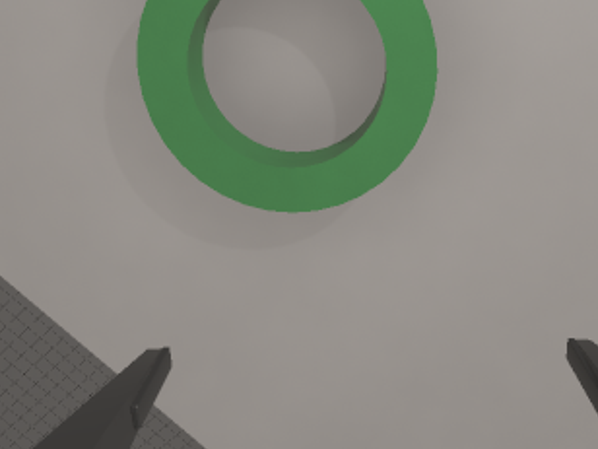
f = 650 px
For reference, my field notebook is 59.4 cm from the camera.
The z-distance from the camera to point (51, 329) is 124.1 cm.
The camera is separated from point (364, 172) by 25.8 cm.
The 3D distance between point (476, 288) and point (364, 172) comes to 8.6 cm.
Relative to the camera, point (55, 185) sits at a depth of 30.1 cm.
